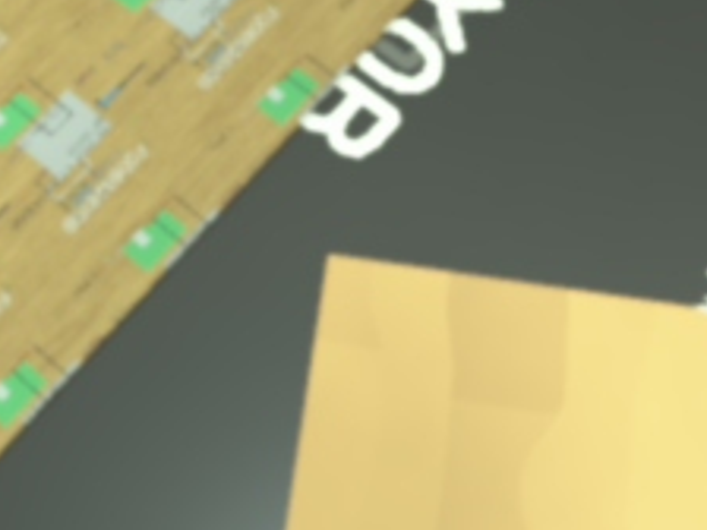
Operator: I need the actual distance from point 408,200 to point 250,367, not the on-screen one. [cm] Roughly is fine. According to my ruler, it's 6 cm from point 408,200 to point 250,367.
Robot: 6
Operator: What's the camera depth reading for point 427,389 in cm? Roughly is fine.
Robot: 27
